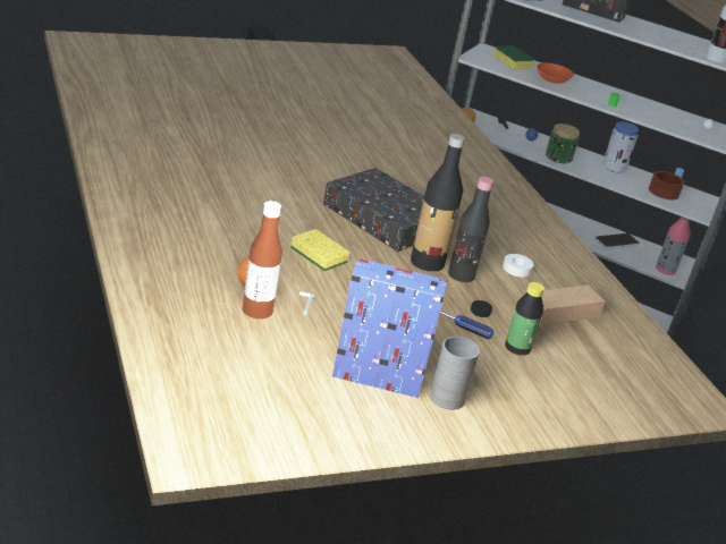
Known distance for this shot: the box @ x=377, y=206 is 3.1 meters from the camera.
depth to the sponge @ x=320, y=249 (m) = 2.92
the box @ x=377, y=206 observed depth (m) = 3.1
